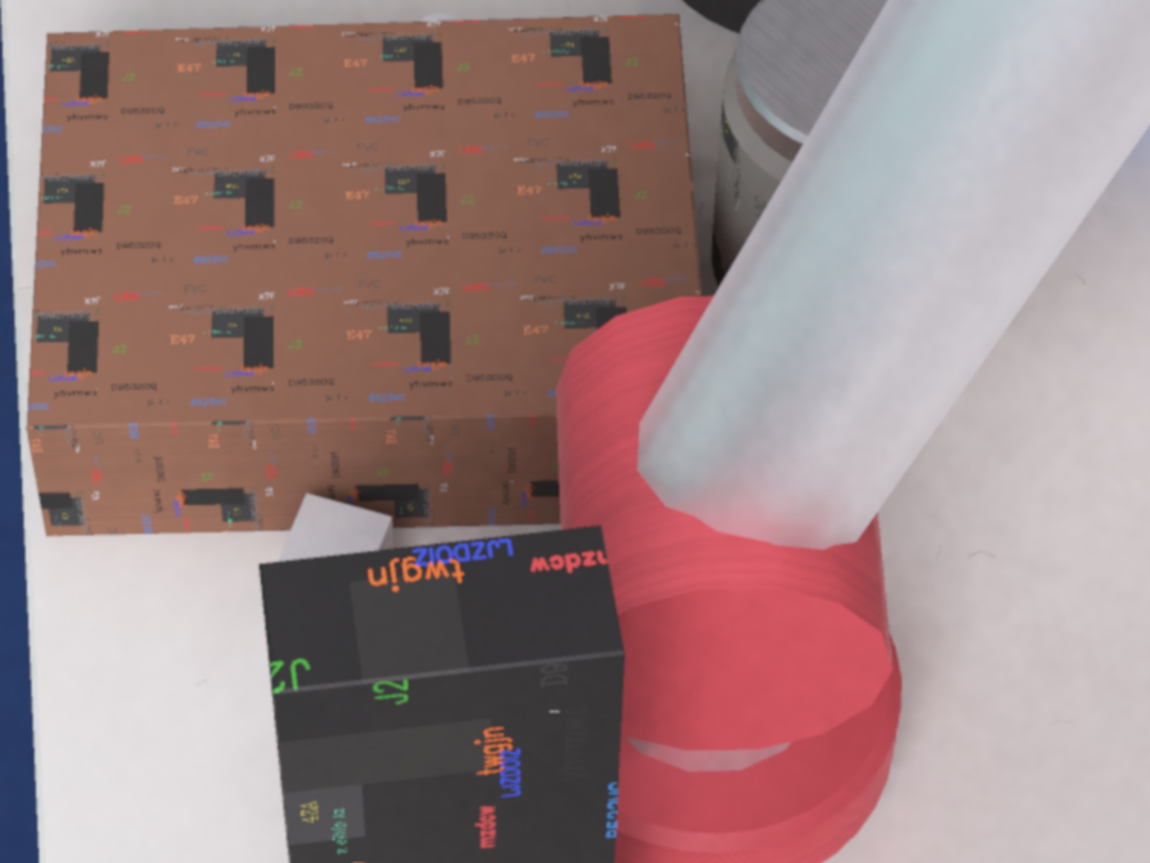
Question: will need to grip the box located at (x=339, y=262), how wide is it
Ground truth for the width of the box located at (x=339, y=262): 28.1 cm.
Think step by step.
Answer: Actual size = 28.1 cm (your figure)
Answer: 28.1 cm
